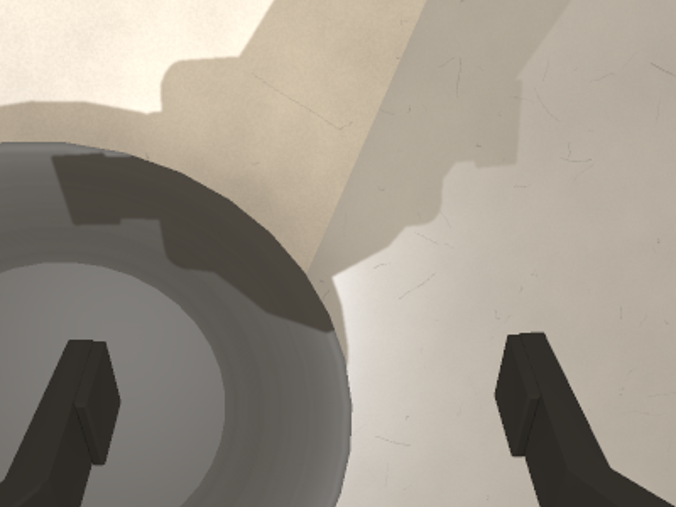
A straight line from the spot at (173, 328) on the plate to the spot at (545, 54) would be 14.6 cm long.
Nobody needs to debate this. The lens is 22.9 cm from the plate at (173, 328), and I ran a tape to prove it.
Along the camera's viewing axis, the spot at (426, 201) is 24 cm out.
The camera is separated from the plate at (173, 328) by 22.9 cm.
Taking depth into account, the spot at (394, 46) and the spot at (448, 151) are 3.9 cm apart.
